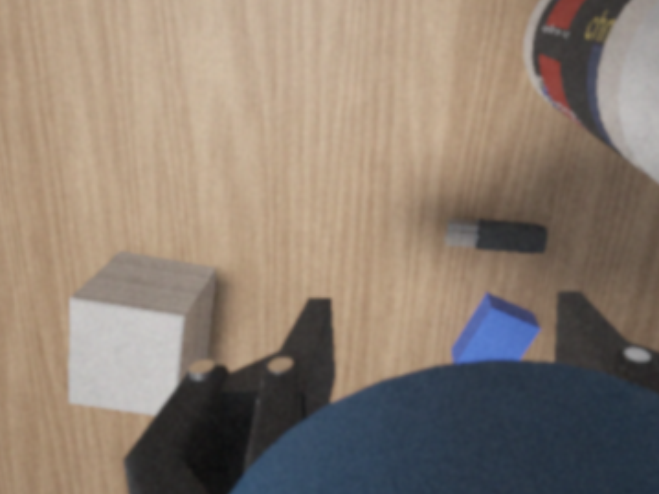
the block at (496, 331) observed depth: 10.4 inches
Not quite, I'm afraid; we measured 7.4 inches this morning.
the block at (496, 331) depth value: 7.4 inches
